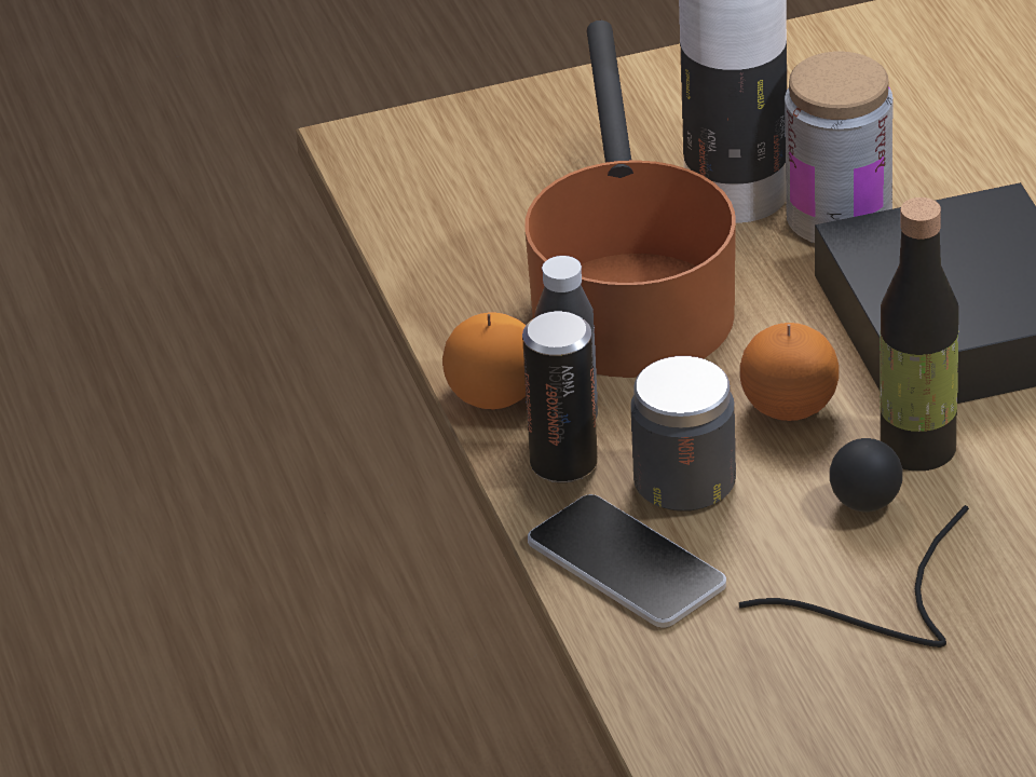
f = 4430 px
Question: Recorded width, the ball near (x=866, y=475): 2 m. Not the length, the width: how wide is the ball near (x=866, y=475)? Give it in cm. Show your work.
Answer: 2 m can't be right, so I'll go by the picture.
Distance ≈ 338.6 cm
Endpoints: (830, 474), (901, 474)
Span in pixels = 901 - 830 = 71 px
Actual span = distance * span in pixels / focal length = 338.6 * 71 / 4430 = 5.4 cm
